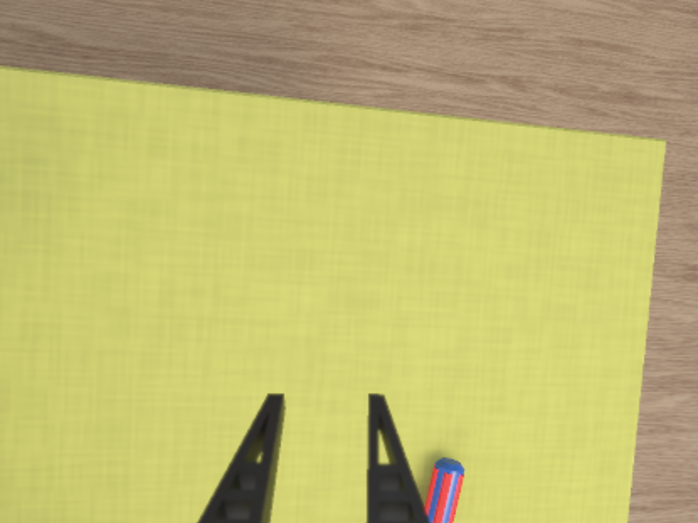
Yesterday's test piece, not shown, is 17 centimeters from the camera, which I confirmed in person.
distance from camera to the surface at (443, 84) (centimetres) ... 116.3
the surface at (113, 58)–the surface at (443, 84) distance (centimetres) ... 56.2
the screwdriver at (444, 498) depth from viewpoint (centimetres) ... 36.2
